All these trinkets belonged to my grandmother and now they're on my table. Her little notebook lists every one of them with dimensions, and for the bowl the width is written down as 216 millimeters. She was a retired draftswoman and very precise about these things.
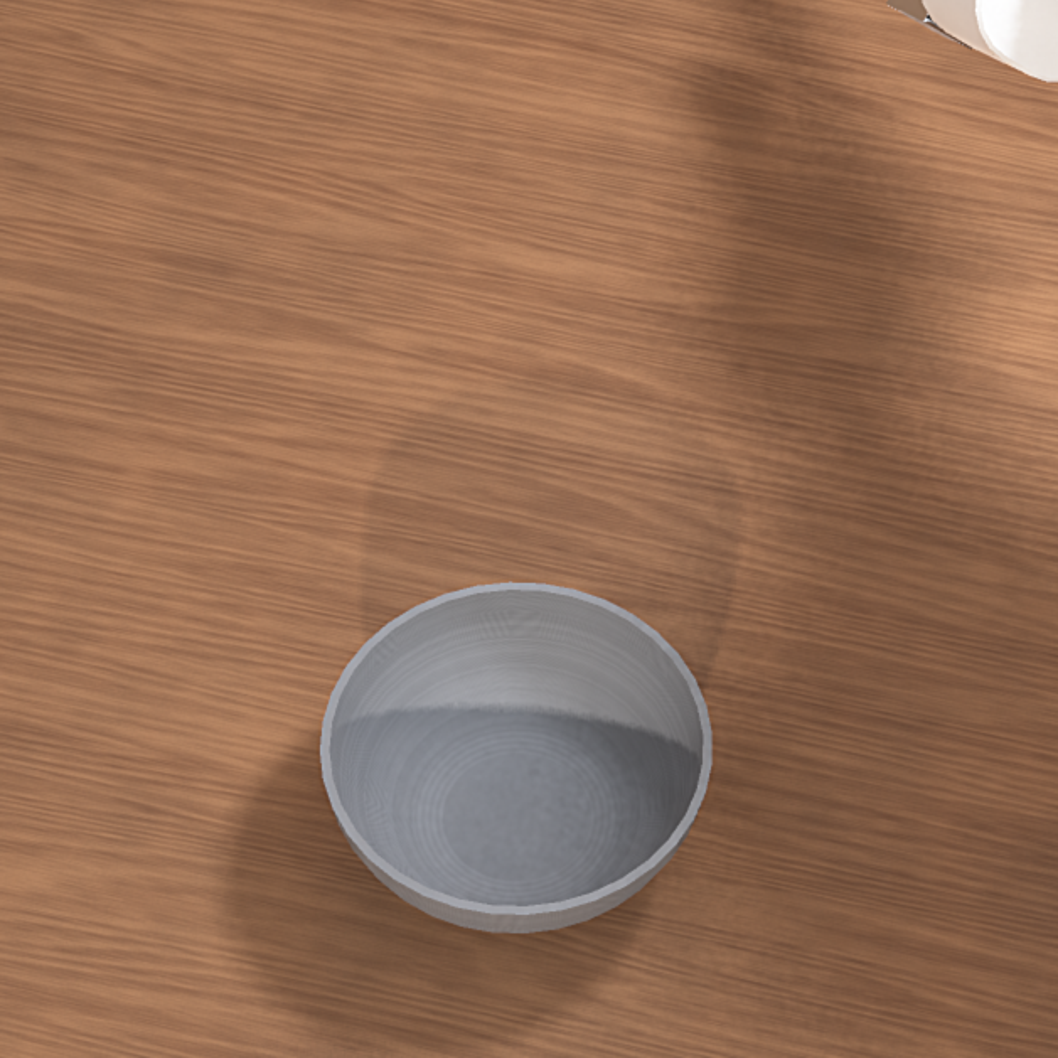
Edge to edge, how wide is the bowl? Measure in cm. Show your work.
Real size: about 21.6 cm (given)
No estimate is needed, so the answer is 21.6 cm.
